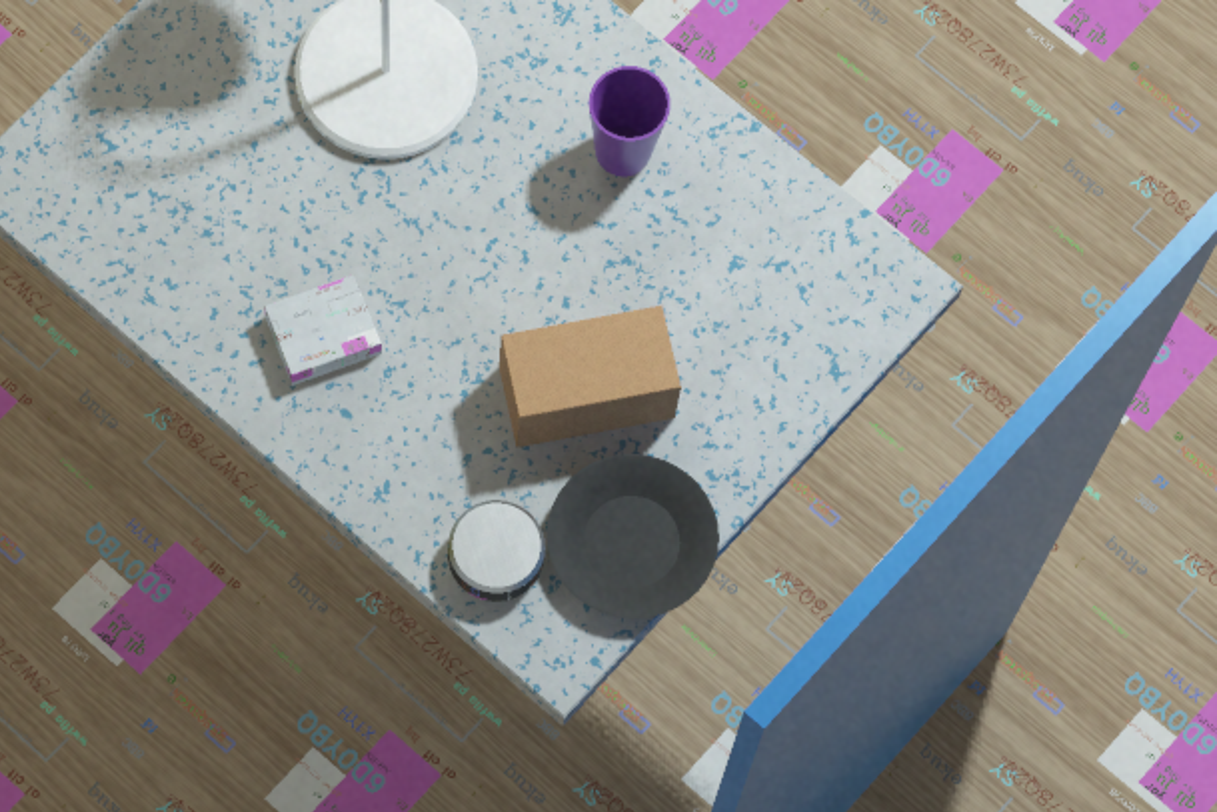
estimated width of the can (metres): 0.08
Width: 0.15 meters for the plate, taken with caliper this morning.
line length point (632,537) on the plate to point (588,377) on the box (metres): 0.15
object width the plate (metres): 0.15
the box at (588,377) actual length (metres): 0.15
